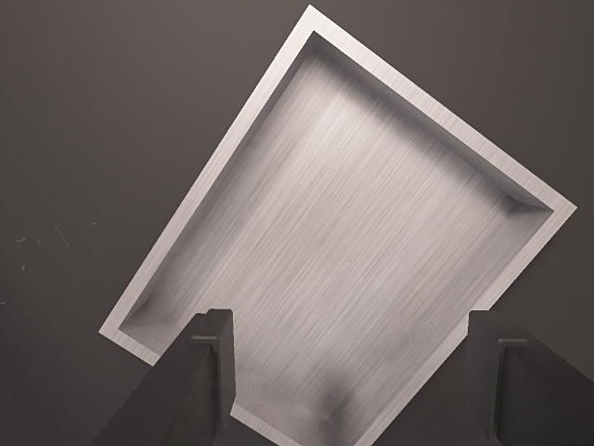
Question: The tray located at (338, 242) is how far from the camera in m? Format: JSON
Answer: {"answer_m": 0.19}

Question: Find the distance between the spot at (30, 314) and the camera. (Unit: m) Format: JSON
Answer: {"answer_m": 0.206}

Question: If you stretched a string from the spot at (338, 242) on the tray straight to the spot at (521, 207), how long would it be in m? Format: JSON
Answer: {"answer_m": 0.084}

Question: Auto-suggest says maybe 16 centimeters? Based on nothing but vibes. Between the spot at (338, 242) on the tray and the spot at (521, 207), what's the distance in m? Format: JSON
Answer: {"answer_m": 0.084}

